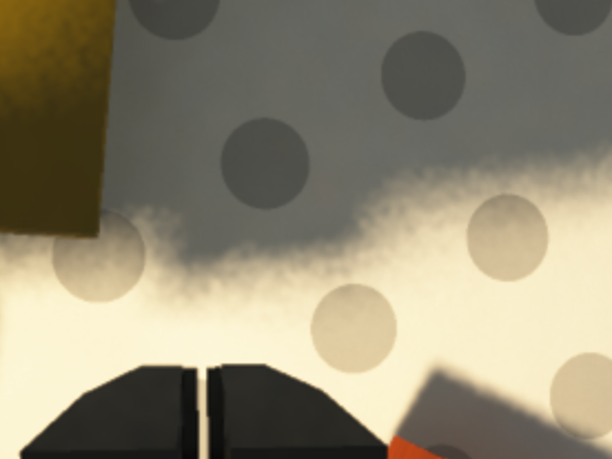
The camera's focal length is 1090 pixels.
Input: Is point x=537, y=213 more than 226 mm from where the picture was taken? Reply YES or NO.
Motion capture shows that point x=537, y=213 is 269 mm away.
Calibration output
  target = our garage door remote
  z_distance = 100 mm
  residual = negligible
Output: YES
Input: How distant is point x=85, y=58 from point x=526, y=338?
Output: ~129 mm
